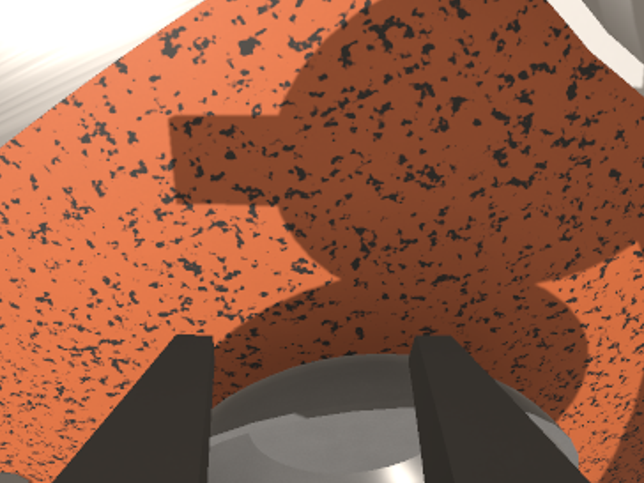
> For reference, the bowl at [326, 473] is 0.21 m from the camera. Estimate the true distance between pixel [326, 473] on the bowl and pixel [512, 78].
0.151 m.
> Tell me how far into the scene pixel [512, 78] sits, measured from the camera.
0.117 m.
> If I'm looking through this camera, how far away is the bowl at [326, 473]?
0.21 m.
